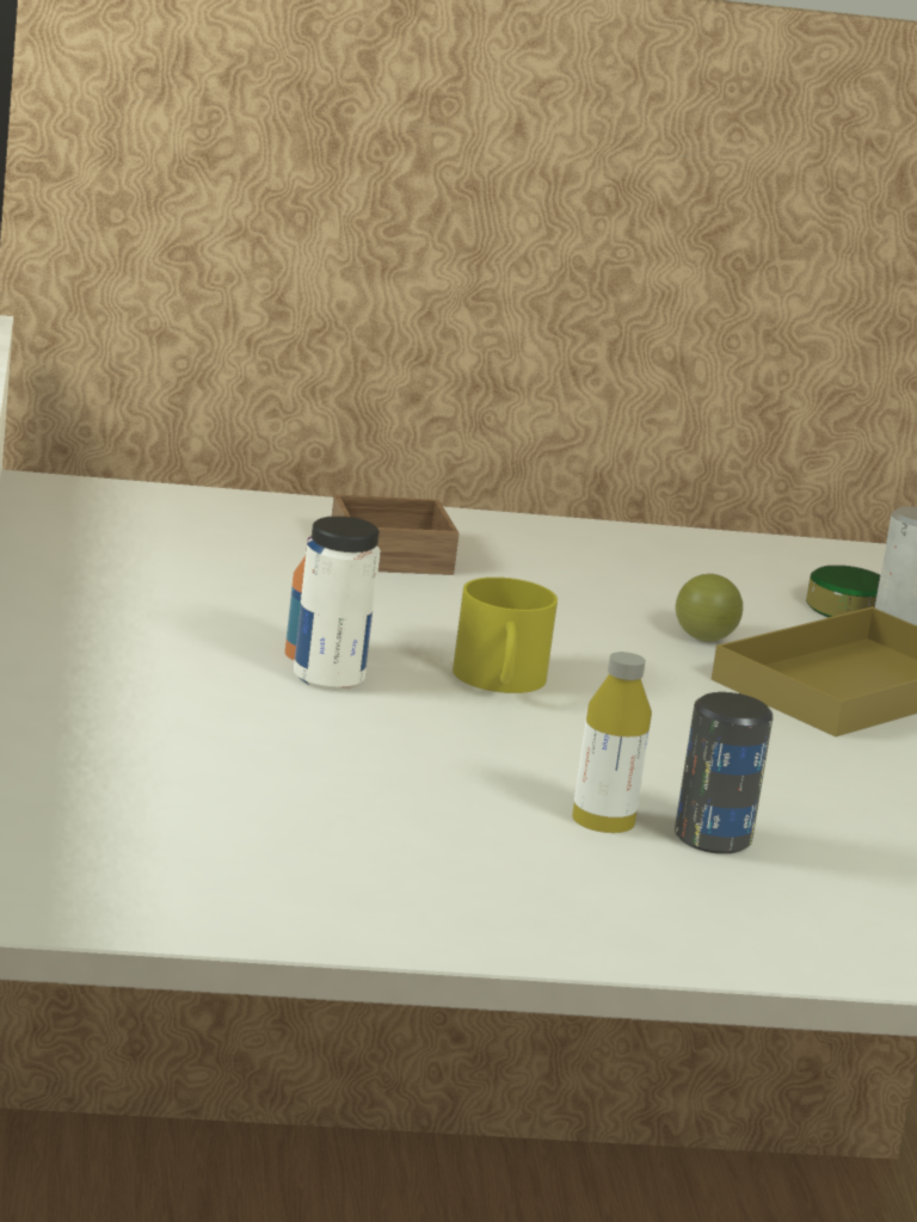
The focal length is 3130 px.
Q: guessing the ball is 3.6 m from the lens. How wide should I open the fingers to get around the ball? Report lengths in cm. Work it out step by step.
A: Distance from the camera ≈ 305.2 cm
Endpoints: (675, 607), (743, 607)
Size in pixels = 743 - 675 = 68 px
Actual size = distance from the camera × size in pixels / focal length = 305.2 × 68 / 3130 = 6.6 cm
